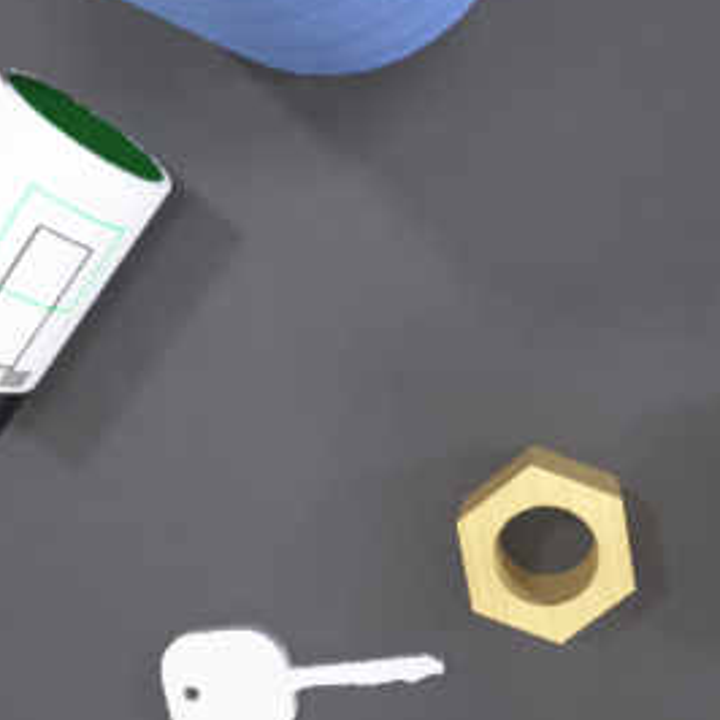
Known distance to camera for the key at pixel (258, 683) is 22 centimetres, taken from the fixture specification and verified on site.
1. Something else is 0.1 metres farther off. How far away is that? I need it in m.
0.32 metres.
